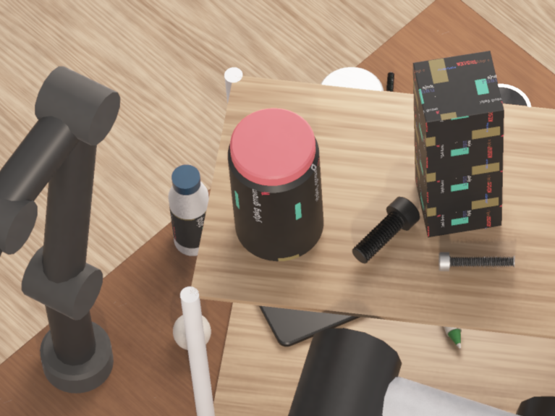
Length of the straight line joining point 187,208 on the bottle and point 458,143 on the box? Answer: 0.47 m.
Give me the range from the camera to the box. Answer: 3.13 m.
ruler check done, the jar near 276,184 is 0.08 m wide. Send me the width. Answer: 0.08 m.
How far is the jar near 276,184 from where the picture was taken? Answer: 2.97 m.
